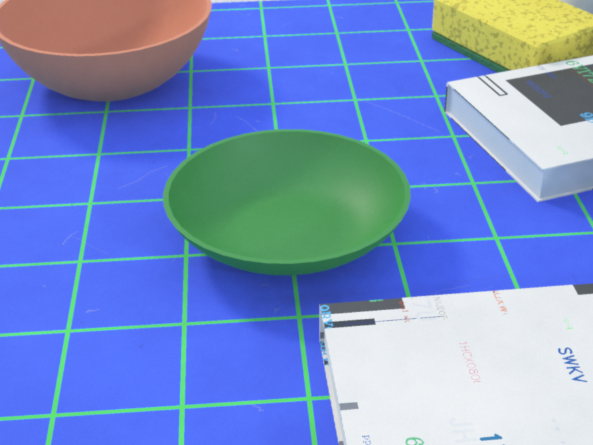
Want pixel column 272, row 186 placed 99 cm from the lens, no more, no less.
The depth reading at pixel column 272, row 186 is 58 cm.
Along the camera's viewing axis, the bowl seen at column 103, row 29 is 74 cm out.
